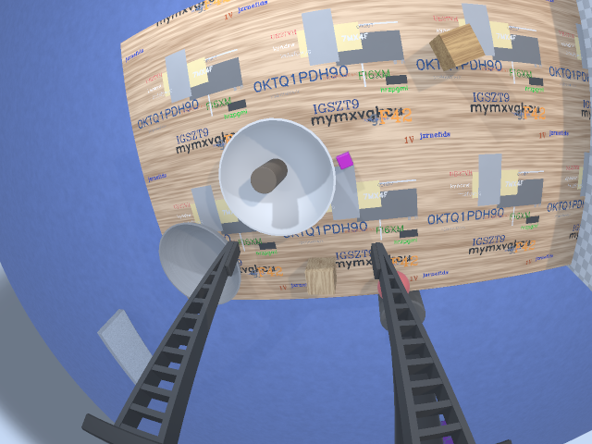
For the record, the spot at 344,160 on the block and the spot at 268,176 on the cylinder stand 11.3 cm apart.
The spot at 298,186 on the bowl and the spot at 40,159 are 212.1 cm apart.
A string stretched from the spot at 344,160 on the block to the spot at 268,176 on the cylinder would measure 11.3 cm.
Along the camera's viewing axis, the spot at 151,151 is 47.4 cm out.
